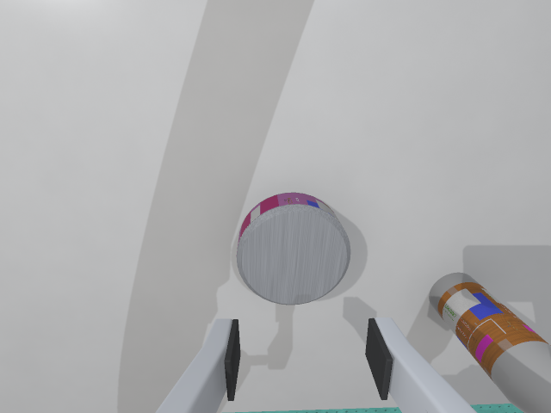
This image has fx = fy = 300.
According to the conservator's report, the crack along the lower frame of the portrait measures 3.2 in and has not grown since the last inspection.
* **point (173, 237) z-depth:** 10 in
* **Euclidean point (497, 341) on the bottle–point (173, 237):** 10 in
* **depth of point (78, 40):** 8 in
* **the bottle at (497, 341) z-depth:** 8 in
